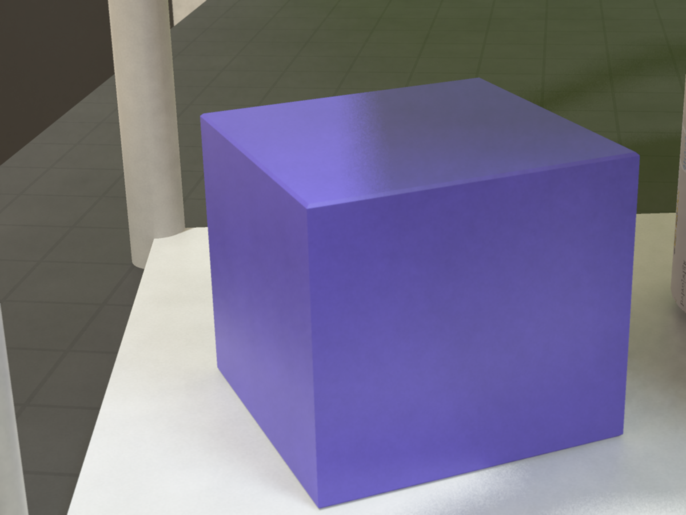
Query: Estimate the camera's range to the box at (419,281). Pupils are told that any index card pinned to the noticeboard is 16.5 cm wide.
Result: 32.1 cm.
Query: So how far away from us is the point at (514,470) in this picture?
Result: 34.8 cm.
